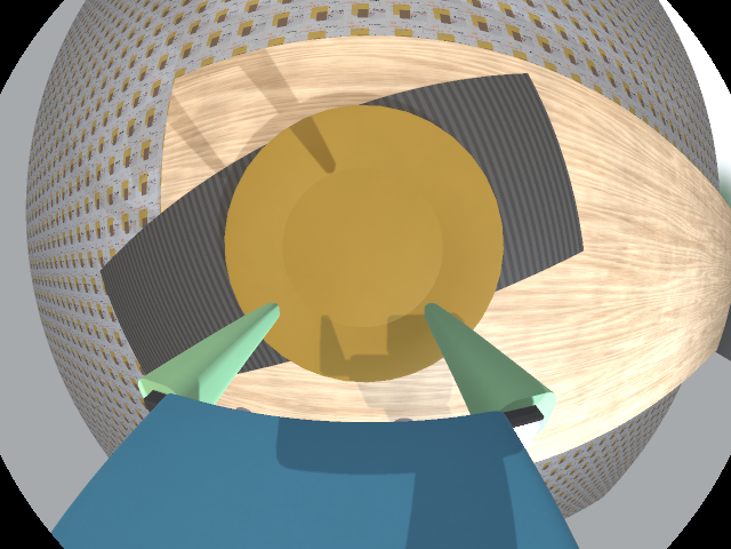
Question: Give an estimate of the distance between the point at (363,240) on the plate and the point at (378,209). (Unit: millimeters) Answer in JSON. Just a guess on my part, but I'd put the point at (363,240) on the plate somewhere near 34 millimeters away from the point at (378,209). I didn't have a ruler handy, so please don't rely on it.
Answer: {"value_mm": 29}

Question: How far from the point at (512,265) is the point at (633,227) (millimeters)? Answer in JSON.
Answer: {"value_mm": 228}

